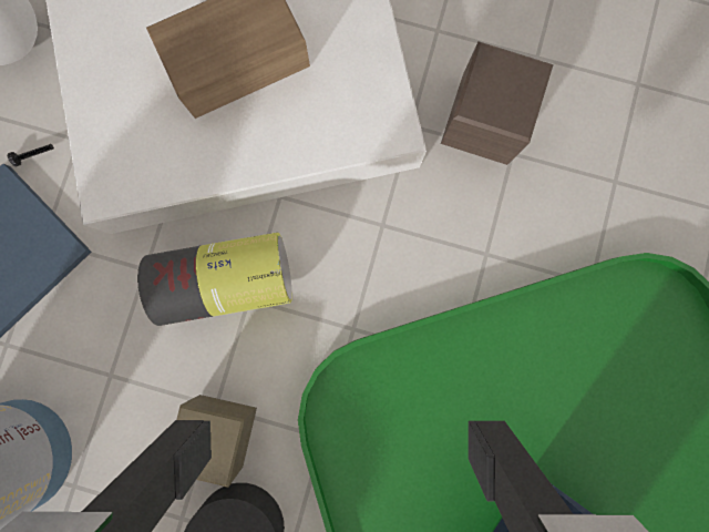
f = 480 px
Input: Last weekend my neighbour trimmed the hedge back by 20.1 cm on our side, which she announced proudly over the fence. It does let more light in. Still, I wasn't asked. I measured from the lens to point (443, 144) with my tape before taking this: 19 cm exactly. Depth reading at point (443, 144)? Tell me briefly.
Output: The distance between the lens and point (443, 144) is 19 cm.
